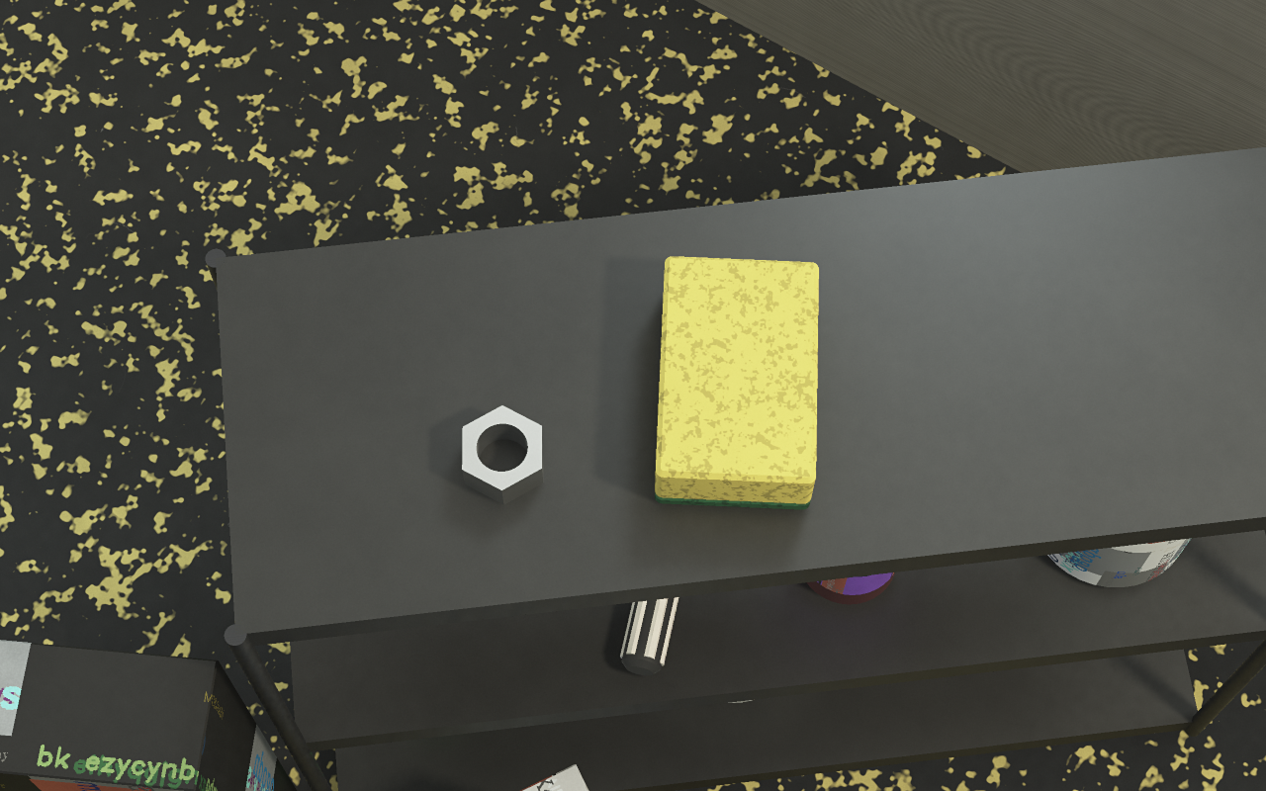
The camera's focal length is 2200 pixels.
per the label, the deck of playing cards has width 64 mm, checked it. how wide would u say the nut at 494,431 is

about 32 mm

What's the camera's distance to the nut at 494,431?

about 895 mm

